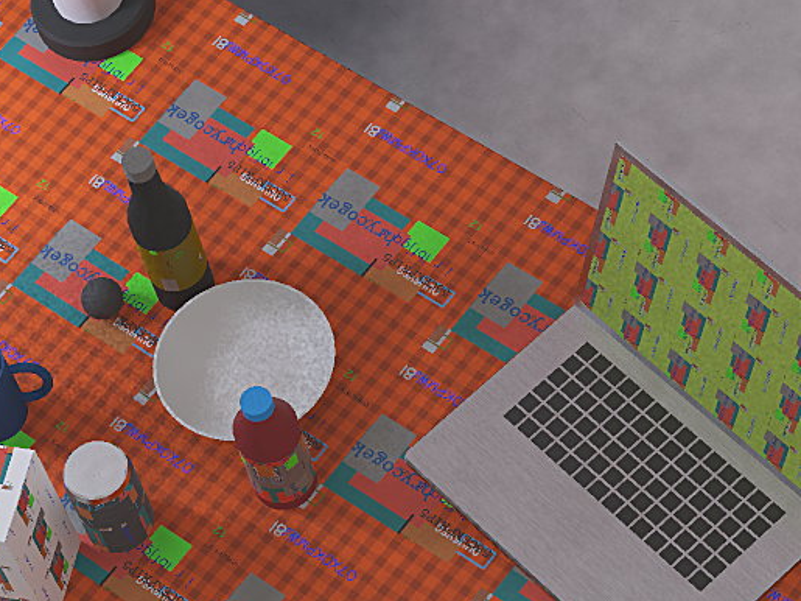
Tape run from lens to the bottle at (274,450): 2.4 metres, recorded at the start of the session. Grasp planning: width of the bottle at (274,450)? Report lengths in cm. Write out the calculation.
Depth ~ 240.0 cm (as stated)
Edges: (243, 458), (303, 435)
Size in the image = sqrt((303 - 243)**2 + (458 - 435)**2) = 64 px
Focal length ~ 3080 px
True size = depth * size in the image / focal length = 240.0 * 64 / 3080 = 5.0 cm
